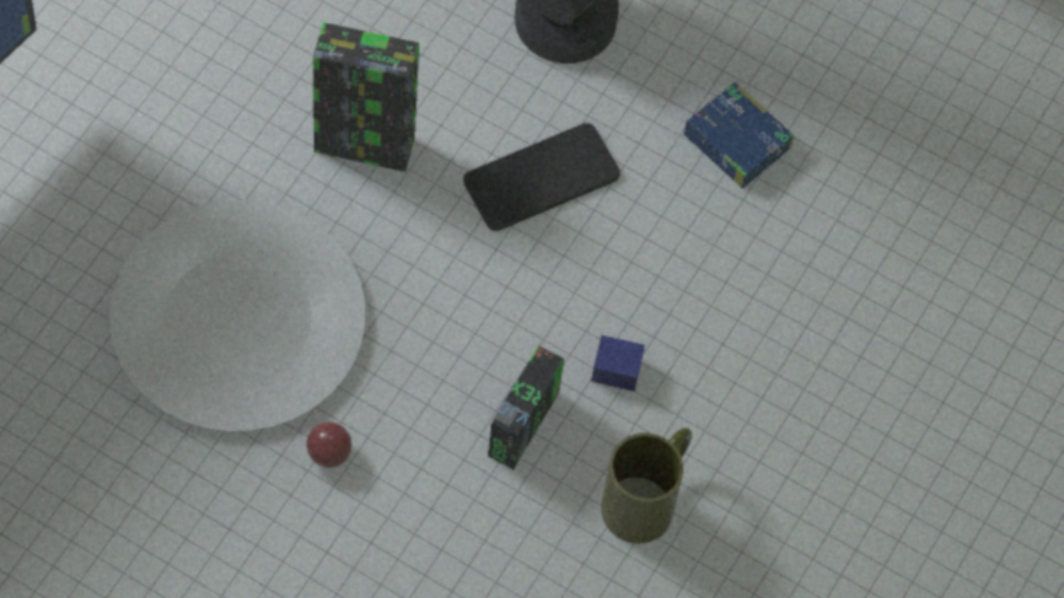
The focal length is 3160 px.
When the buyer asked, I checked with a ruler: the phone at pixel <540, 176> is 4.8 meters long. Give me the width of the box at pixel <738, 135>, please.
Roughly 0.09 meters
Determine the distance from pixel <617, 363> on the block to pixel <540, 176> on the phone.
Roughly 0.22 meters
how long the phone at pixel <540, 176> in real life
4.8 meters can't be right. It looks like about 0.14 meters.
